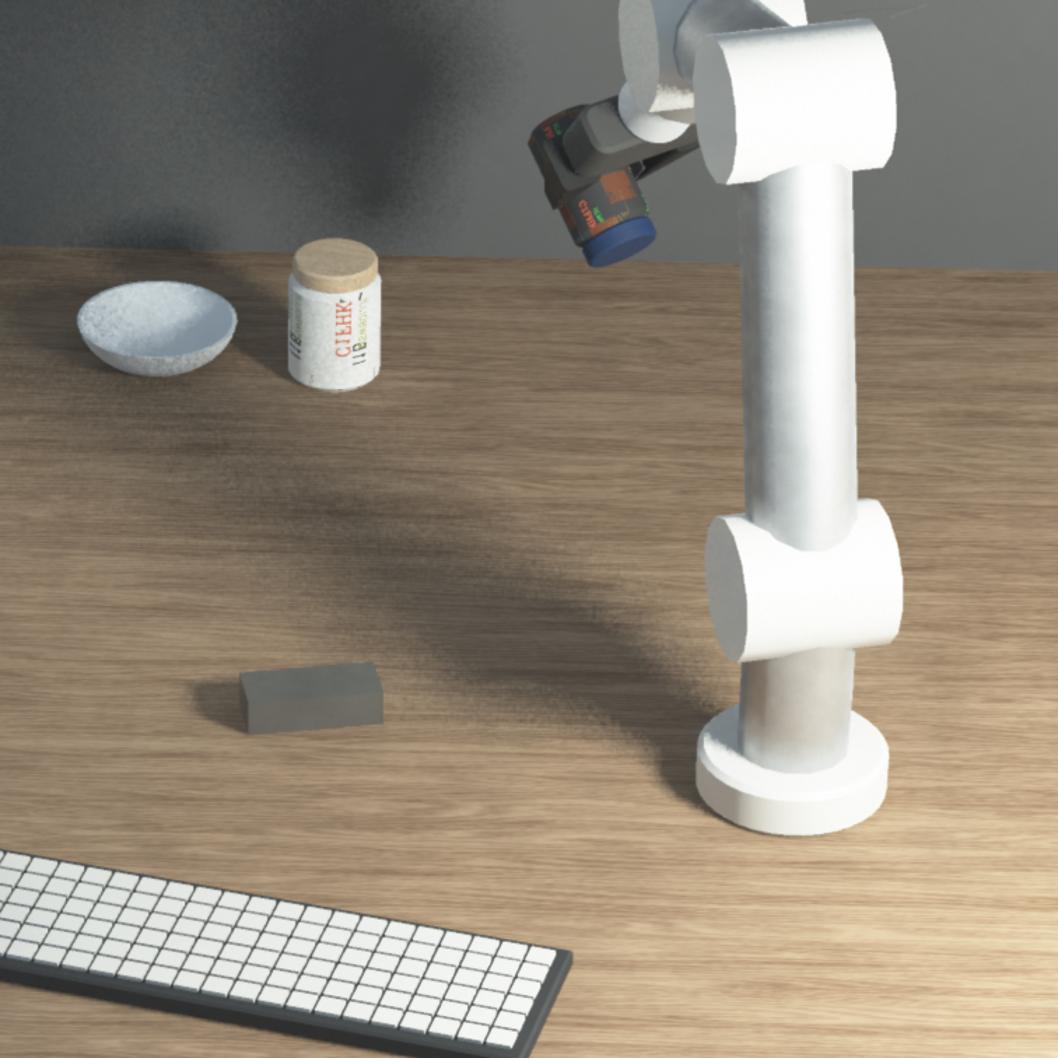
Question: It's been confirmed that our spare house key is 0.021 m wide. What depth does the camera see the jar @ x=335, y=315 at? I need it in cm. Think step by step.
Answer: Physical span ≈ 6.8 cm
Opposite edges: (288, 314), (379, 314)
Span in pixels = 379 − 288 = 91 px
Focal length ≈ 6260 px
Depth = focal length × physical span / span in pixels = 6260 × 6.8 / 91 = 467.8 cm
